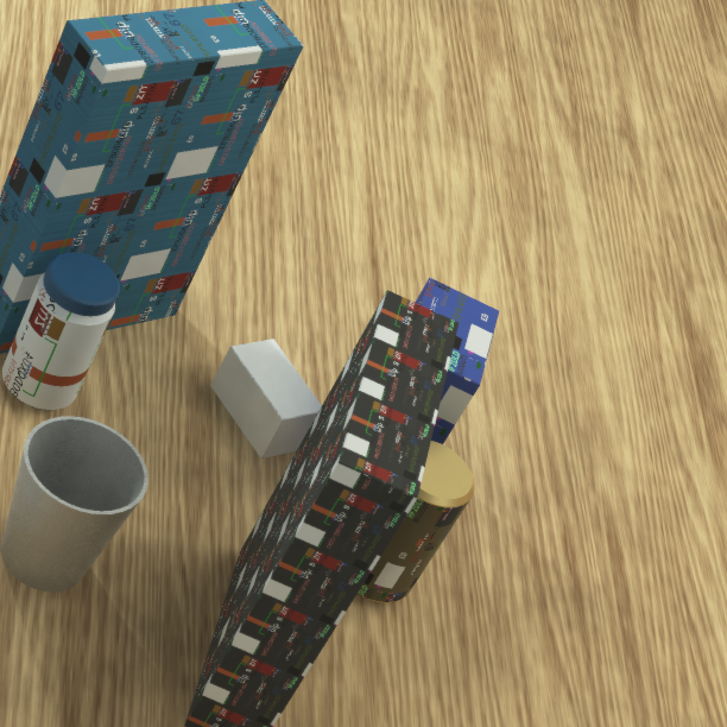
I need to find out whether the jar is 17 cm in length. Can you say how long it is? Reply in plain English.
Maybe 13 cm.
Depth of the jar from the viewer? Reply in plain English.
161 cm, roughly.
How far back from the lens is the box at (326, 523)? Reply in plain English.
About 137 cm.
